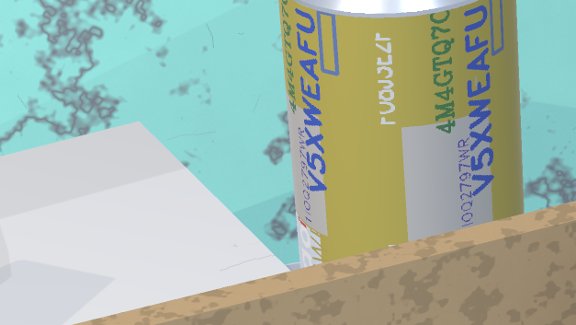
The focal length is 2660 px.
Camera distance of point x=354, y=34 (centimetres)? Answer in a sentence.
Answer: The camera is separated from point x=354, y=34 by 57.4 cm.
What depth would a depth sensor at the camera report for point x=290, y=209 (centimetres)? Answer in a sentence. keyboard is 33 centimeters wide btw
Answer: The camera sees point x=290, y=209 at a depth of 96.5 cm.
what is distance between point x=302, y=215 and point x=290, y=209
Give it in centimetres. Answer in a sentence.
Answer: The direct distance between point x=302, y=215 and point x=290, y=209 works out to 35.5 cm.
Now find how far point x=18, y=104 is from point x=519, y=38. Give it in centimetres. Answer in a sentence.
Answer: The segment joining point x=519, y=38 and point x=18, y=104 has a length of 18.1 cm.
